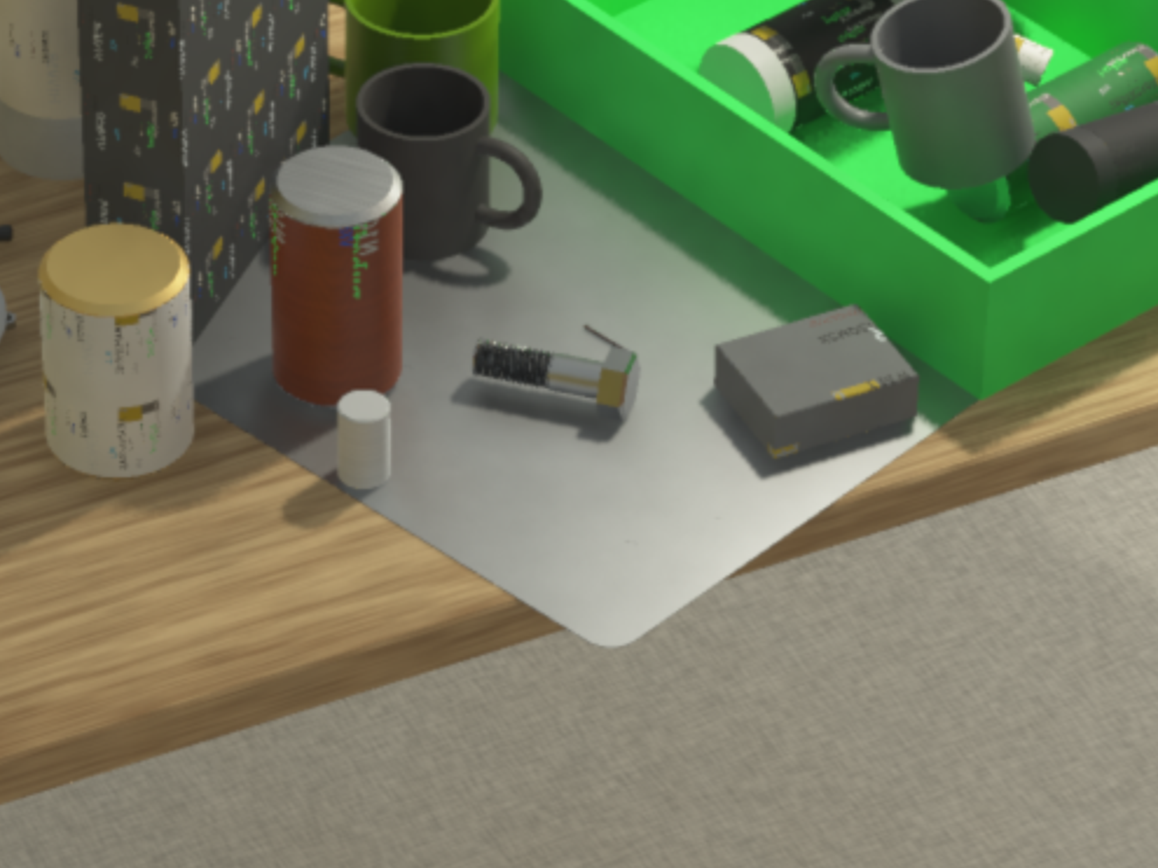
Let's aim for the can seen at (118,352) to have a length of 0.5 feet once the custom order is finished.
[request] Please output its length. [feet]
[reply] 0.4
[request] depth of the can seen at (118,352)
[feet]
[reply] 9.7
